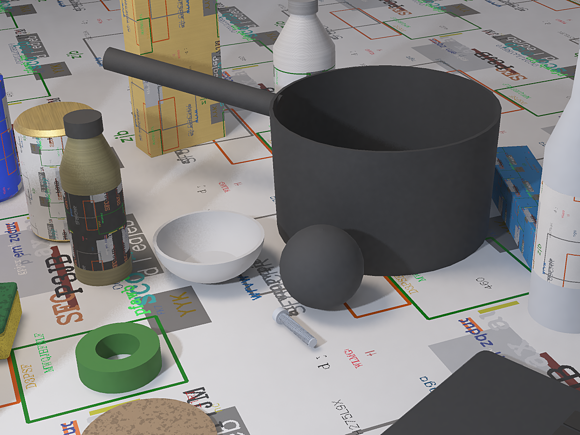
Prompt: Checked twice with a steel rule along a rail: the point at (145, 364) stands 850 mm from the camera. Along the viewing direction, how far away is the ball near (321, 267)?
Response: 906 mm.

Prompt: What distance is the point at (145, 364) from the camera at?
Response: 850 mm.

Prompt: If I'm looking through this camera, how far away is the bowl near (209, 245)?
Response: 1056 mm.

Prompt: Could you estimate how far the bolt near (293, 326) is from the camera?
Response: 913 mm.

